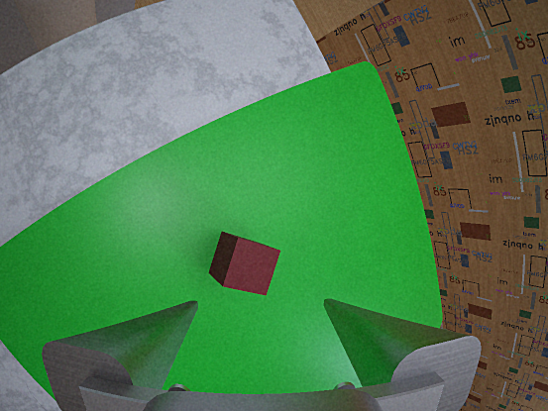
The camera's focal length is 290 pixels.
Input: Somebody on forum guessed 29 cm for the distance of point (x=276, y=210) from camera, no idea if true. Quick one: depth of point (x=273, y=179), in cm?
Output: roughly 21.4 cm
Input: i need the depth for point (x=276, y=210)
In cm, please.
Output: roughly 21.6 cm
